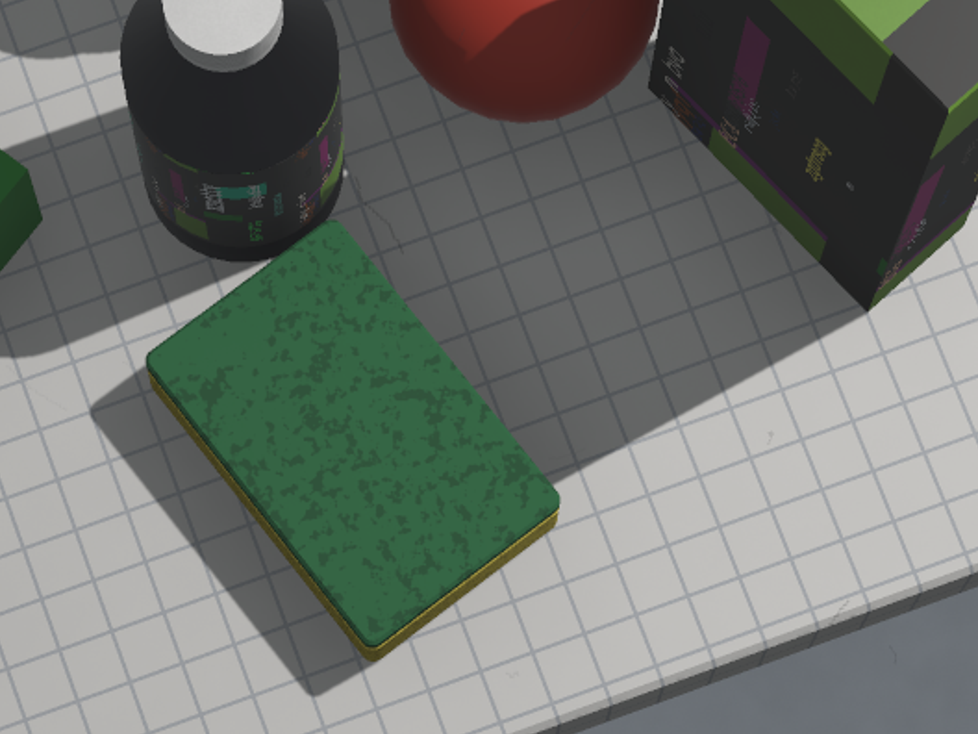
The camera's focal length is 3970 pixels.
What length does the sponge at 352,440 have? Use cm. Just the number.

10.5

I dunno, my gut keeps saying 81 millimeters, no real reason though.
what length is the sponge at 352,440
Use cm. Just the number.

10.5

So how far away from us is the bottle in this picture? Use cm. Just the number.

101.8

